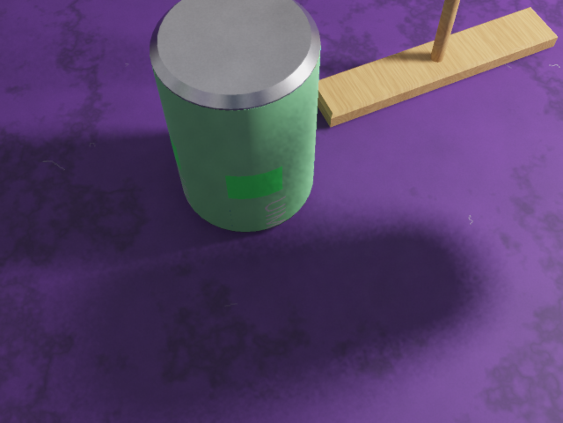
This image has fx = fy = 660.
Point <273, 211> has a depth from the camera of 34cm.
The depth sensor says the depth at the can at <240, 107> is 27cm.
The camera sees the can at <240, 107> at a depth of 27cm.
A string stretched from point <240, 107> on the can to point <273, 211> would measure 8.8cm.
